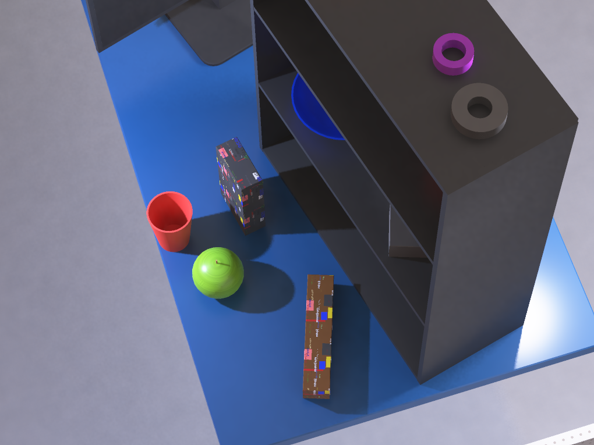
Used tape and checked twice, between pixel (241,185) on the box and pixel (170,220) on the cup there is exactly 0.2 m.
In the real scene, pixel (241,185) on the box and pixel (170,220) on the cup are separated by 0.2 m, point to point.
